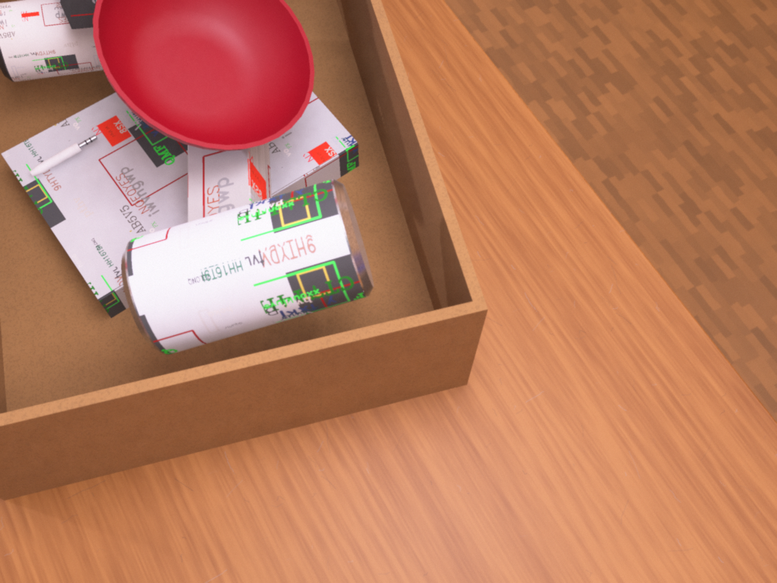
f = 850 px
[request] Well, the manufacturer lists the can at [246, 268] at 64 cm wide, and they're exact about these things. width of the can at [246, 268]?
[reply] That 64 cm doesn't fit this picture. I'd estimate 64 millimetres.
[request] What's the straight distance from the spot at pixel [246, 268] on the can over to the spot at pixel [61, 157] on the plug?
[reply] about 240 millimetres
